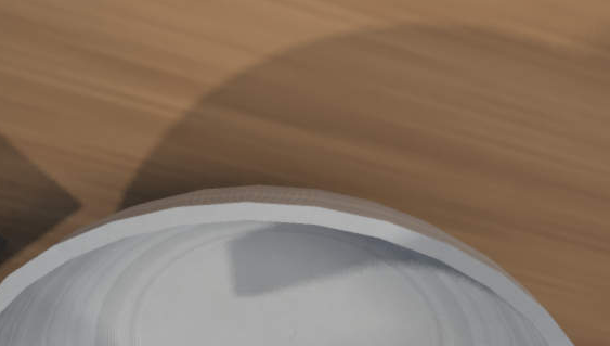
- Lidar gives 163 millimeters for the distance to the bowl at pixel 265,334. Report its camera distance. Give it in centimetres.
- That's 16.3 cm.
